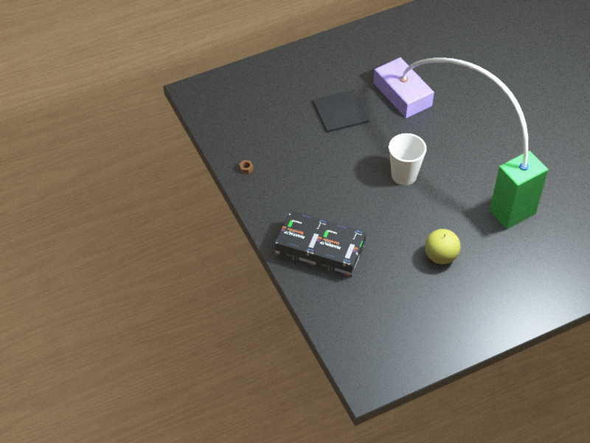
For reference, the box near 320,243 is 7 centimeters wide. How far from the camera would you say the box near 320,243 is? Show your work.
Actual size = 7.0 cm (your figure)
Edge pixels: (313, 265), (326, 221)
Size in pixels = √((326 - 313)² + (265 - 221)²) = 46 px
Focal length ≈ 1120 px
Distance from the camera = focal length × actual size / size in pixels = 1120 × 7.0 / 46 = 170.4 cm
